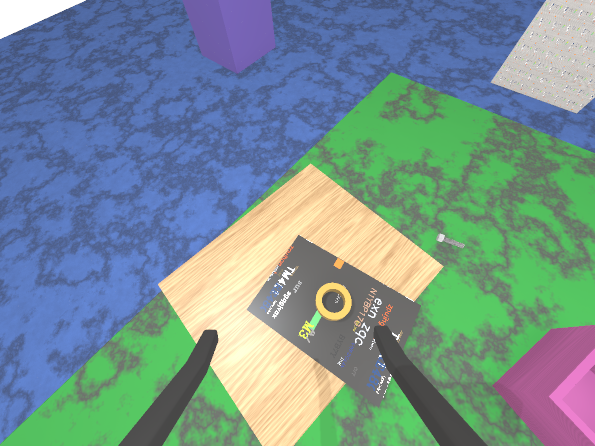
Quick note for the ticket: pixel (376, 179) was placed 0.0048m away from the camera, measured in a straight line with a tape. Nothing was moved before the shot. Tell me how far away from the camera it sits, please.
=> About 0.482m, going by the photo. Is 0.0048m a typo?
